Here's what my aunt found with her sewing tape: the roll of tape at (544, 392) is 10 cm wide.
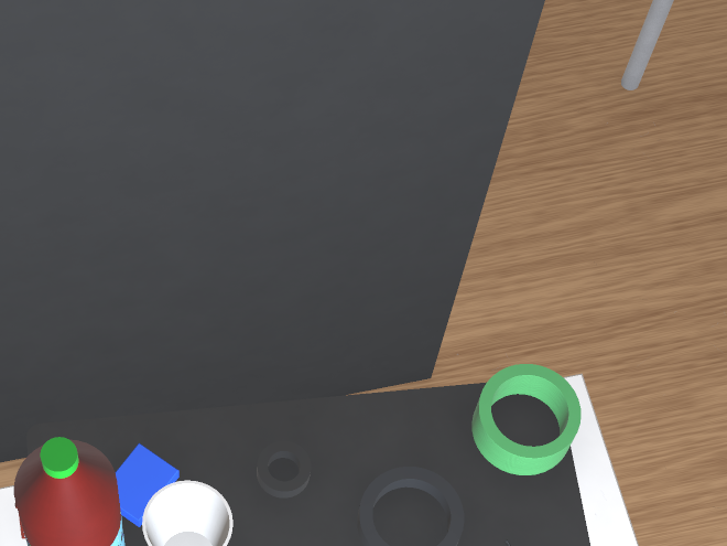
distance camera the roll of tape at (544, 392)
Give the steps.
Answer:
True size ≈ 10.0 cm (as stated)
Opposite edges: (480, 397), (571, 442)
Apparent size = √((571 - 480)² + (442 - 397)²) = 102 px
Focal length ≈ 1740 px
Depth = focal length · true size / apparent size = 1740 · 10.0 / 102 = 170.6 cm
